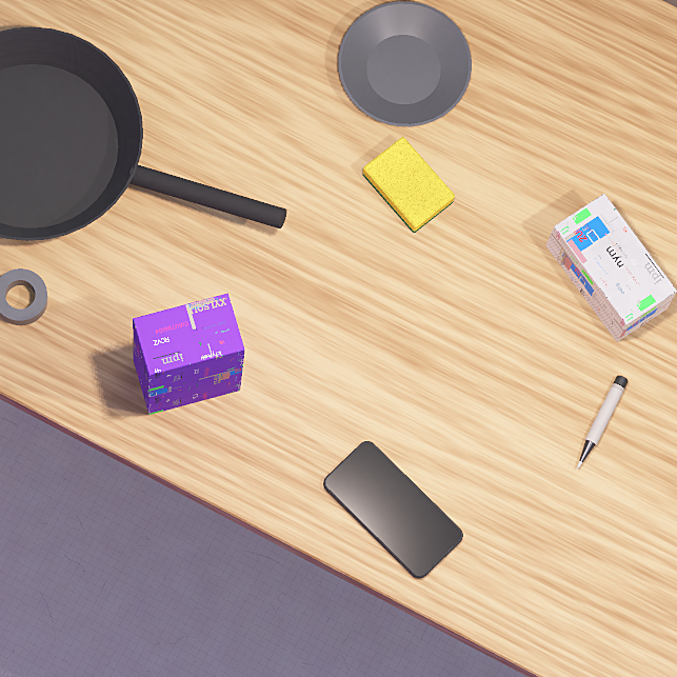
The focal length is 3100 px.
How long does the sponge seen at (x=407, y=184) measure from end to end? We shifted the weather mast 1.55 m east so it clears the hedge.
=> 0.09 m
